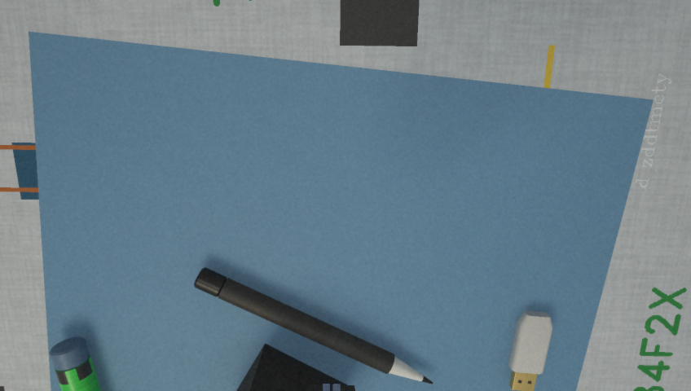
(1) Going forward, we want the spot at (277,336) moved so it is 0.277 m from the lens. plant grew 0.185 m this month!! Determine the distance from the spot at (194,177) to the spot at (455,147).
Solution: 0.129 m.
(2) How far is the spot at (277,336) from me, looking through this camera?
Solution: 0.242 m.
